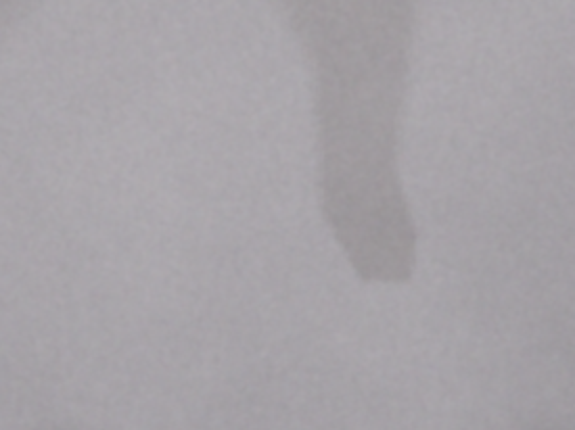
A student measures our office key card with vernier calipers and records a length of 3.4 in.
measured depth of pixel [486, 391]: 6 in
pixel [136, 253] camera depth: 5.4 in
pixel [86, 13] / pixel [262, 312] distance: 2.3 in
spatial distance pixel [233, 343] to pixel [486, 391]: 2 in
